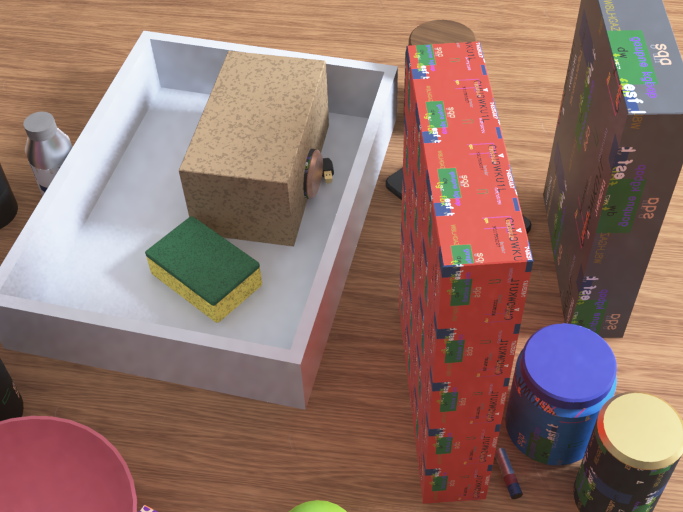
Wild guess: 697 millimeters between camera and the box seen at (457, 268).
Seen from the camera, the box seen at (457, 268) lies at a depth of 561 millimeters.
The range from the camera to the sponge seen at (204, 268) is 927 millimeters.
